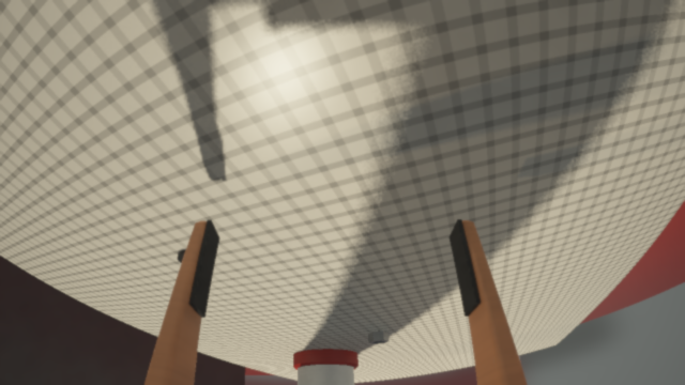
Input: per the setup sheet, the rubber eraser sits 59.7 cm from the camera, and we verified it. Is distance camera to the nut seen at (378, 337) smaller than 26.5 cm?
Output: no
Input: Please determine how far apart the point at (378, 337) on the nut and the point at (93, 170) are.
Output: 30.7 cm
